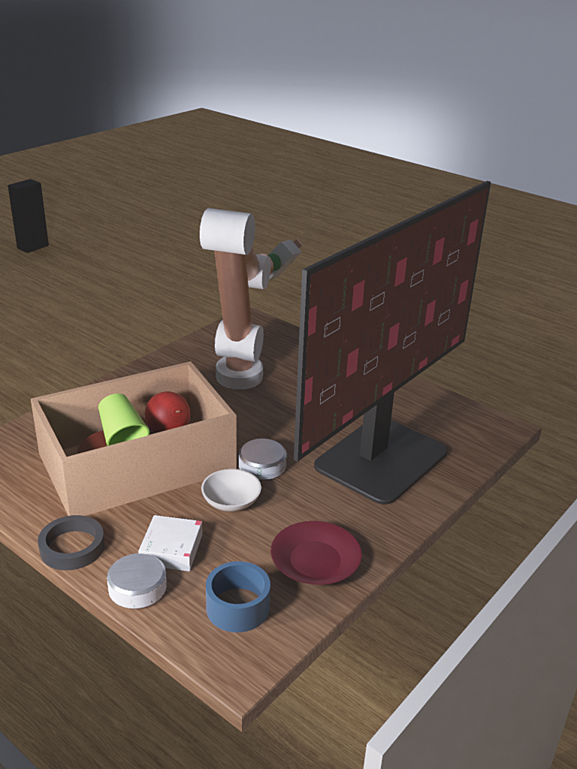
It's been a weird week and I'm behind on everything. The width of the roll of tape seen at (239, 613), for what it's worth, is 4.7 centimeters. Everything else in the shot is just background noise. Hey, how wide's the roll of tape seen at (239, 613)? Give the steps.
Real span ~ 4.7 cm (from the question)
So the width is 4.7 cm.
